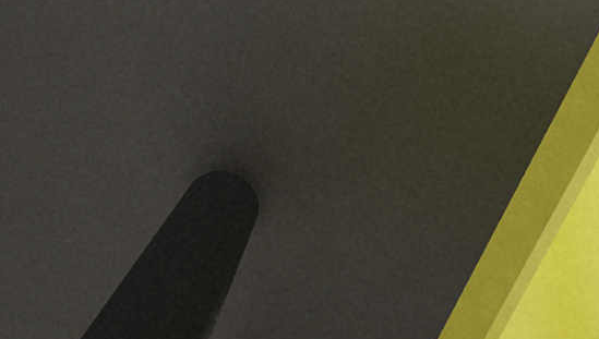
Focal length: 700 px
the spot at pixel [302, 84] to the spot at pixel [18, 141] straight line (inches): 13.5
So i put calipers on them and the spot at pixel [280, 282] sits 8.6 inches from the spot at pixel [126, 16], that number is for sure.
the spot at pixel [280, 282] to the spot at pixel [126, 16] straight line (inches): 8.6
